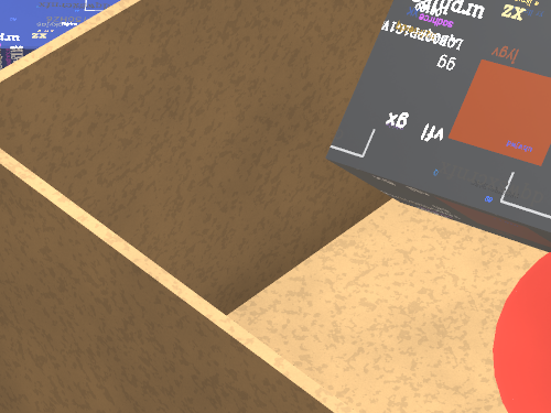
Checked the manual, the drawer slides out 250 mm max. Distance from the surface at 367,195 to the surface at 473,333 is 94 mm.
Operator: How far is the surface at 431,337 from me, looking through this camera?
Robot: The camera is 1017 mm from the surface at 431,337.
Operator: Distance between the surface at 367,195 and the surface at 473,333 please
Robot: Based on your figure, 94 mm.
